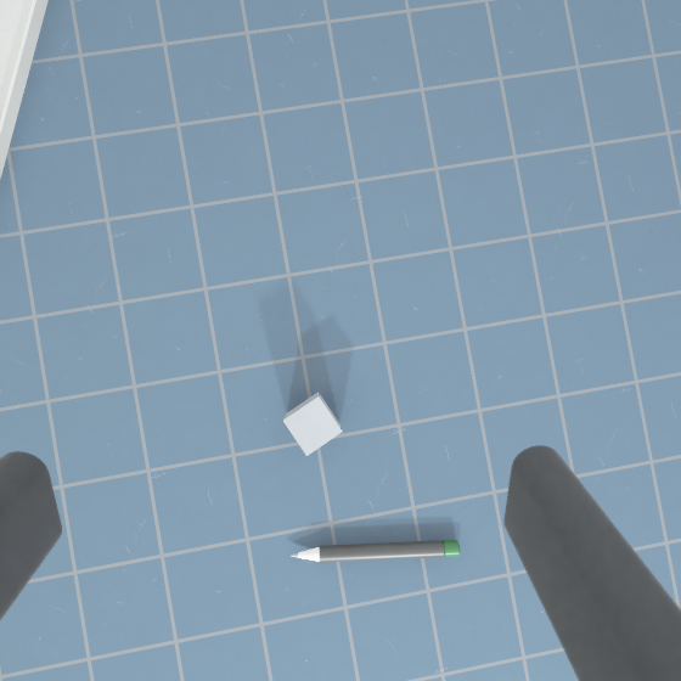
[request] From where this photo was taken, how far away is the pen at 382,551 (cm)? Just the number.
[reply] 31
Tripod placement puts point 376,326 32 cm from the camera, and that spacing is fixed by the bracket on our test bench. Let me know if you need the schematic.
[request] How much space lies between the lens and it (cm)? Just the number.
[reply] 32
